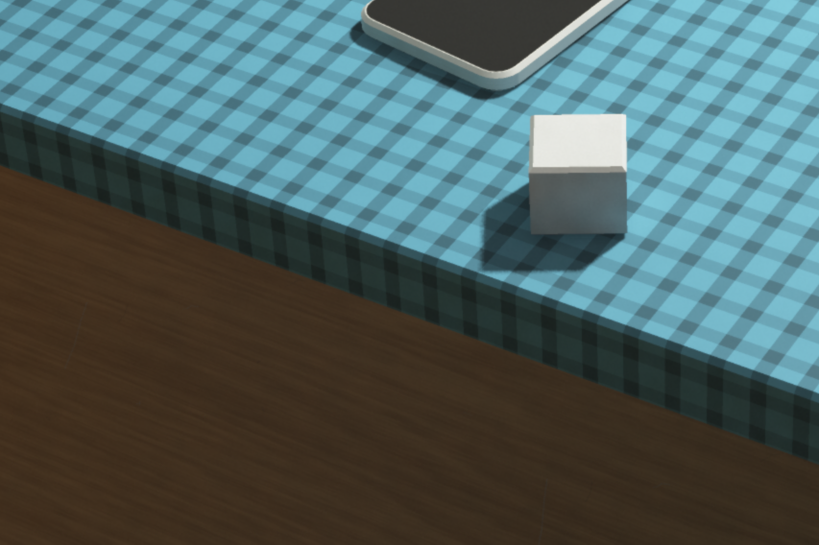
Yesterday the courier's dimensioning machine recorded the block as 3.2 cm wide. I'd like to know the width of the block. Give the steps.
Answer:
Real span = 3.2 cm (as stated)
Answer: 3.2 cm
